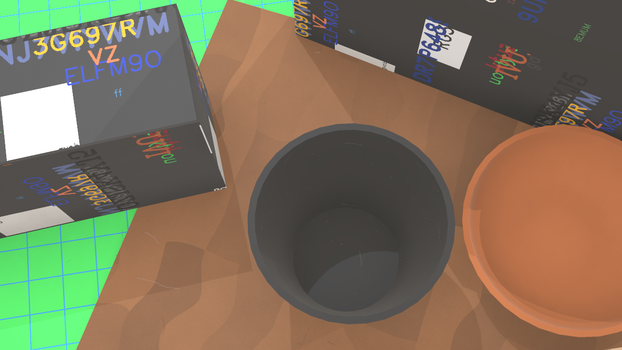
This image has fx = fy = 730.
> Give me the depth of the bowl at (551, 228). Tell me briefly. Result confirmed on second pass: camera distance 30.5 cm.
30.5 cm.
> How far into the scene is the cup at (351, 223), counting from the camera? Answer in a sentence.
The camera is 30.7 cm from the cup at (351, 223).
